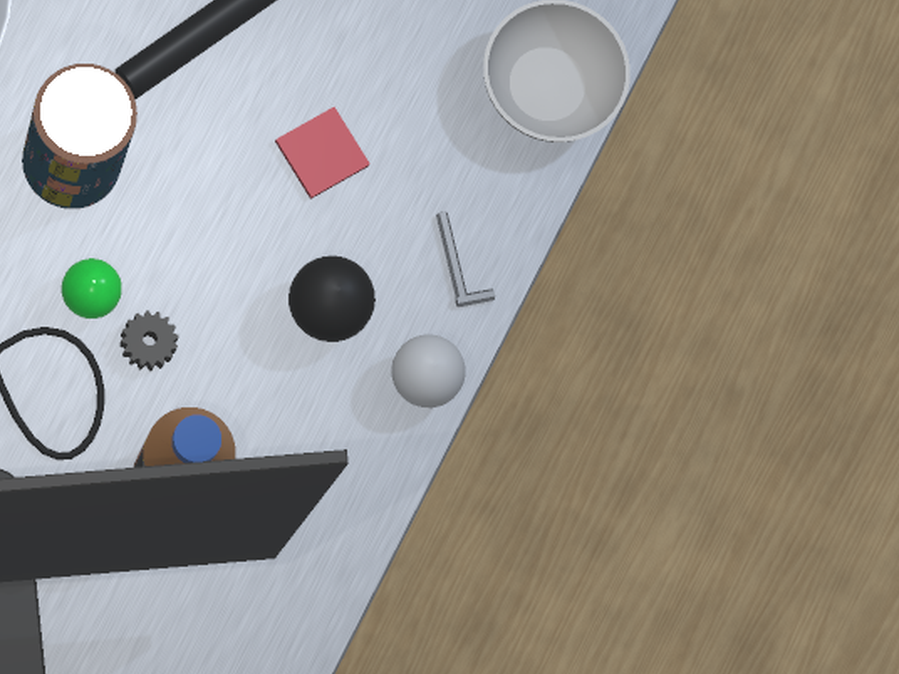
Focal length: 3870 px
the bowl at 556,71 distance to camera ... 2.6 metres
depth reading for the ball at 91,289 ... 2.52 metres
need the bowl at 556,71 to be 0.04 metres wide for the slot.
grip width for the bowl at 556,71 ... 0.1 metres
